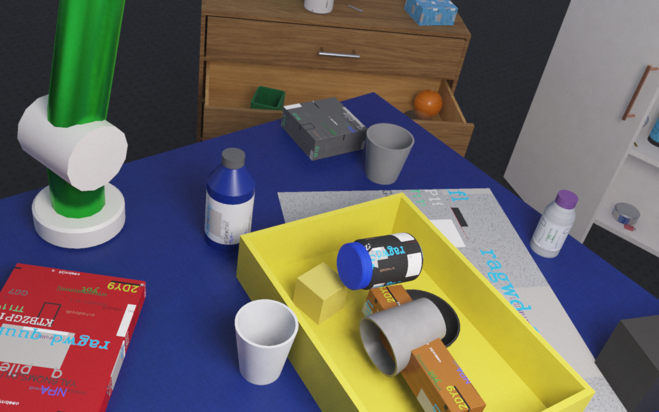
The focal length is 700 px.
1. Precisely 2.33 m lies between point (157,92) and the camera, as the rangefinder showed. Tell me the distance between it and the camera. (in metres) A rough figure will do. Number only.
2.33
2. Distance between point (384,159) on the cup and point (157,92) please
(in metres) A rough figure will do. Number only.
1.5
